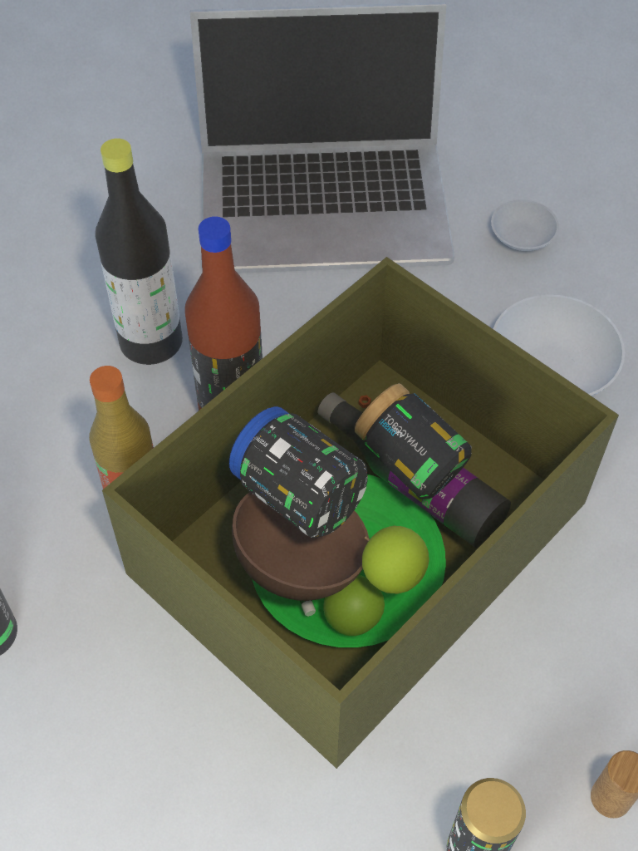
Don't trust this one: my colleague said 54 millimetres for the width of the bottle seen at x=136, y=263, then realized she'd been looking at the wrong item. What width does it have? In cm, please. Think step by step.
Depth ≈ 124.1 cm
Endpoints: (99, 258), (168, 244)
Apparent size = √((168 − 99)² + (258 − 244)²) = 70 px
Focal length ≈ 1160 px
Actual size = depth × apparent size ÷ focal length = 124.1 × 70 ÷ 1160 = 7.5 cm
